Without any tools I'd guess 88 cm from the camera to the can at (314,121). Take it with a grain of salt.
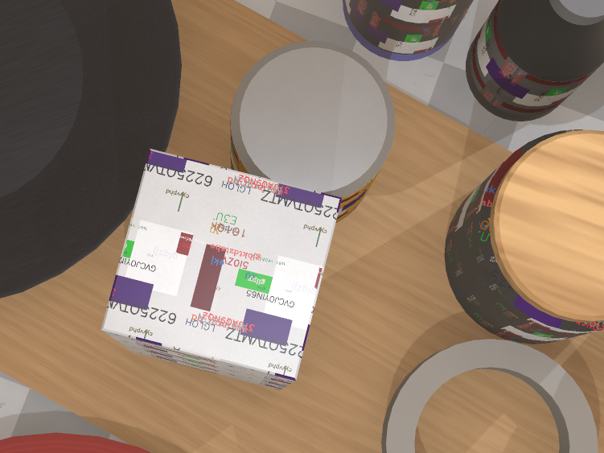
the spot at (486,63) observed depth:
76 cm
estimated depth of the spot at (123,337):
61 cm
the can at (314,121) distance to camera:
69 cm
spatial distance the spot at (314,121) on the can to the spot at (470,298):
13 cm
